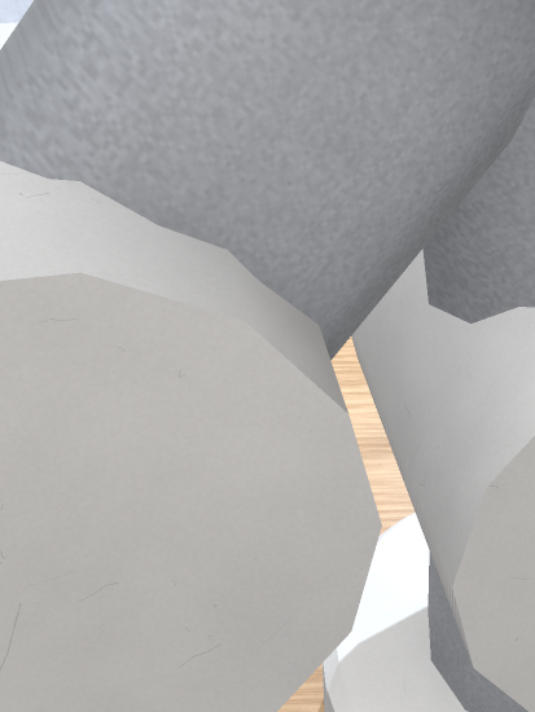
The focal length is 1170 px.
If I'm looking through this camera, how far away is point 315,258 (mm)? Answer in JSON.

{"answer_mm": 190}

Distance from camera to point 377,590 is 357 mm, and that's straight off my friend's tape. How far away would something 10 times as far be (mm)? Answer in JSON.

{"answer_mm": 3570}

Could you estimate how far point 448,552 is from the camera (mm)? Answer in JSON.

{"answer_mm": 236}

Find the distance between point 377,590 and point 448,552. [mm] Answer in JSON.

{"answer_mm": 126}

